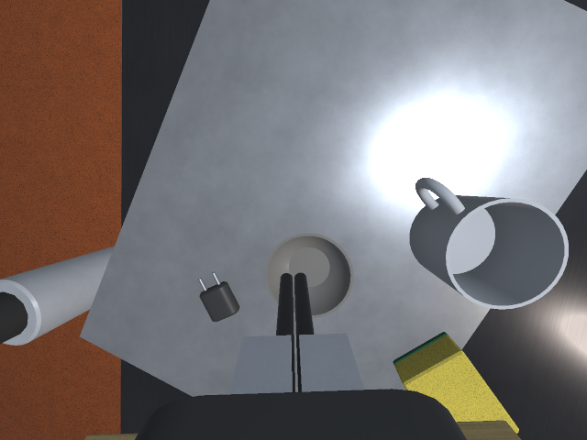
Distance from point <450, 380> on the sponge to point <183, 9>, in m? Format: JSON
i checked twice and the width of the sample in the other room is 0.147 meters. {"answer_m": 0.485}
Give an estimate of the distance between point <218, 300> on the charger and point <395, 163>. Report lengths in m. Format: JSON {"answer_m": 0.252}
